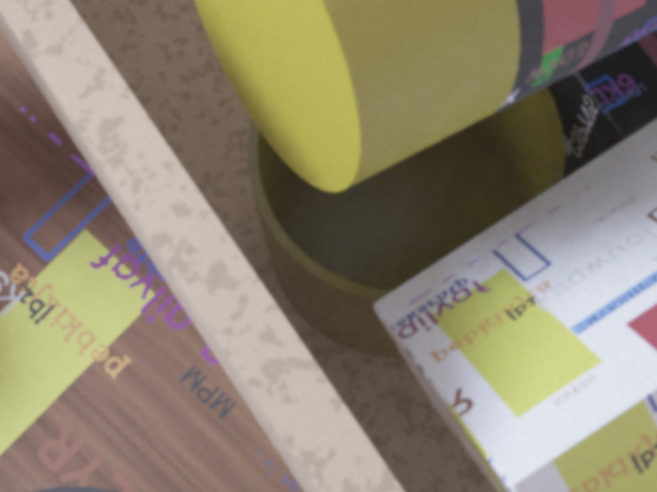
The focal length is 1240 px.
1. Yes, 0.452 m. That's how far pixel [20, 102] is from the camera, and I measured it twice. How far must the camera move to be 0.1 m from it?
0.352 m
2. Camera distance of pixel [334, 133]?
0.258 m
